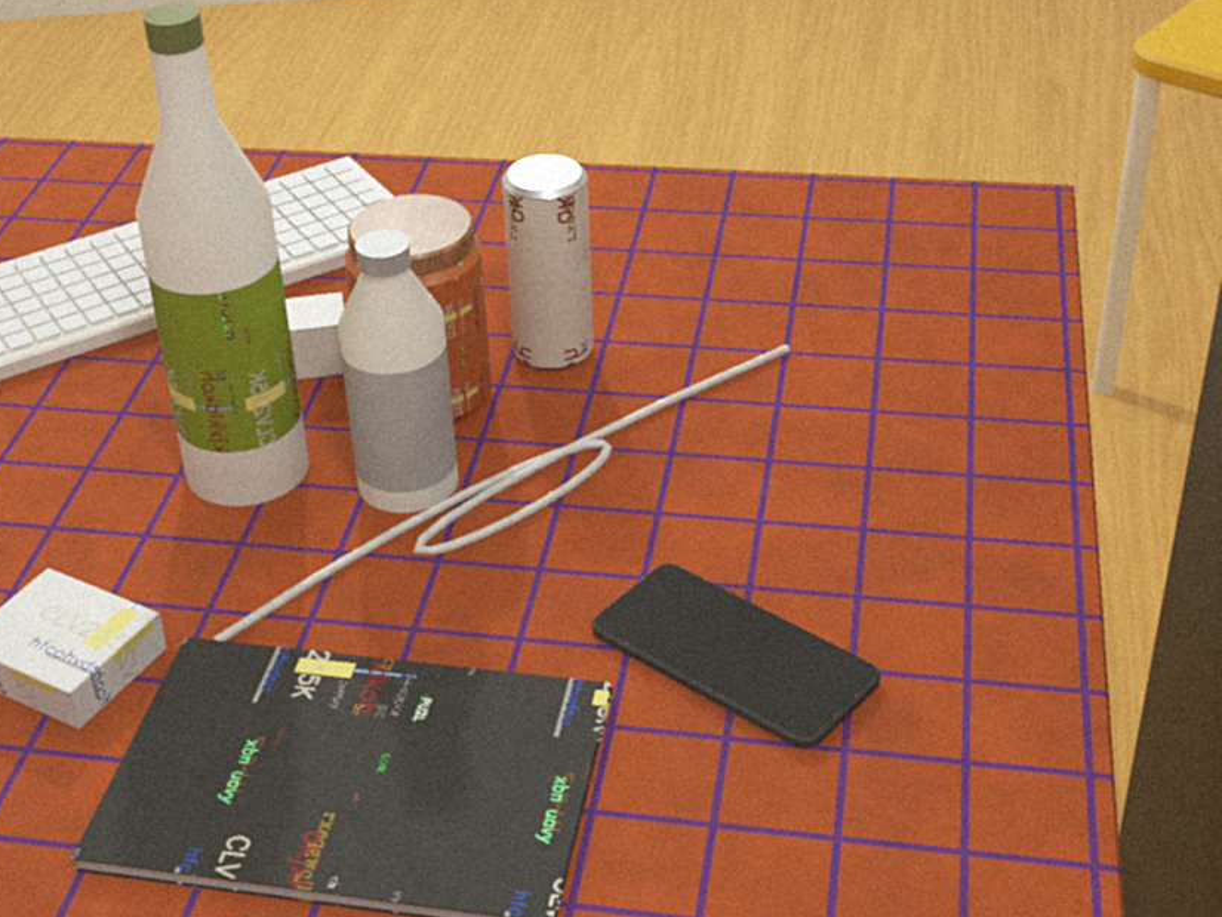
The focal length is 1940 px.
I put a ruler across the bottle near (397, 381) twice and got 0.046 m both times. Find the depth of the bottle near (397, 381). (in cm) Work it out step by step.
Real size ~ 4.6 cm (from the question)
Edges: (344, 376), (447, 366)
Size in the image = sqrt((447 - 344)**2 + (376 - 366)**2) = 103 px
Distance = focal length * real size / size in the image = 1940 * 4.6 / 103 = 86.6 cm
